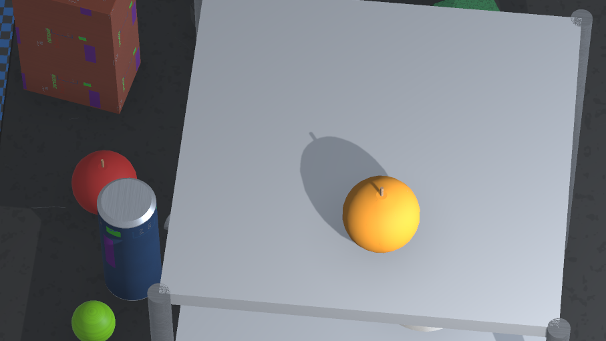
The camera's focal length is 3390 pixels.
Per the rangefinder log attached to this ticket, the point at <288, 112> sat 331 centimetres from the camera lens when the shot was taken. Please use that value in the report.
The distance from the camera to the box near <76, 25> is 370 centimetres.
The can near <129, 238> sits 358 centimetres from the camera.
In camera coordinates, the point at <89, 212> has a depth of 373 centimetres.
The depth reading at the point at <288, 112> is 331 centimetres.
